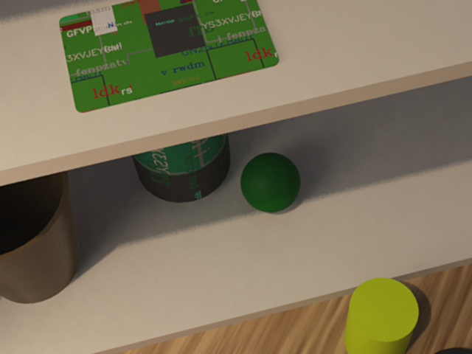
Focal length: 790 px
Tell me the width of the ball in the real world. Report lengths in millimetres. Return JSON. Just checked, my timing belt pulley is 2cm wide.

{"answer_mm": 39}

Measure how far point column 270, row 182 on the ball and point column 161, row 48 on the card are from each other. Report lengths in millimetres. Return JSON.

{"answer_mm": 183}

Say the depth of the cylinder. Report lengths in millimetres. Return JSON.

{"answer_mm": 444}

